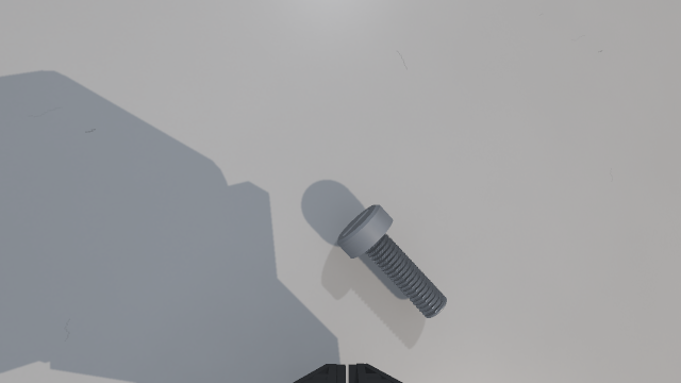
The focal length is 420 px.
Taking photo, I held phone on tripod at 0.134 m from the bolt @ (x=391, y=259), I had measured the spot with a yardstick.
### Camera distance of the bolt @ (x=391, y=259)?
0.134 m

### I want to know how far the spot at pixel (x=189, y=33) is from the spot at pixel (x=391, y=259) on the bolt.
0.099 m

